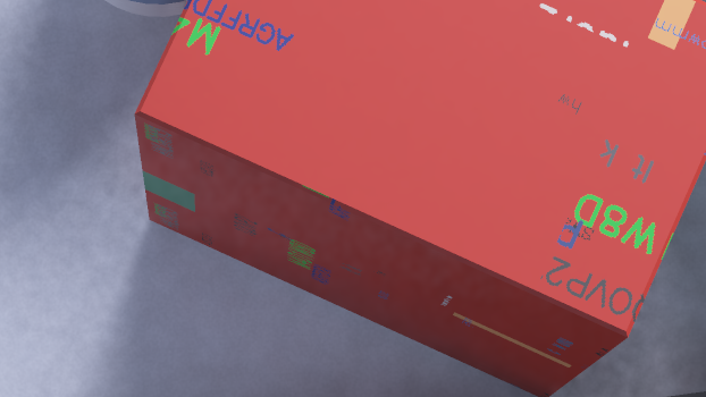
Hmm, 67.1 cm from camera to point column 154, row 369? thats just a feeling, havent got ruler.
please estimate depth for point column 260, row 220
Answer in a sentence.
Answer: The camera depth at point column 260, row 220 is 65.3 cm.
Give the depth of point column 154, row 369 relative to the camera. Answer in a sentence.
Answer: The camera depth at point column 154, row 369 is 73.1 cm.
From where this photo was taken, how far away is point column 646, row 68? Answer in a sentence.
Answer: The range from the camera to point column 646, row 68 is 59.4 cm.
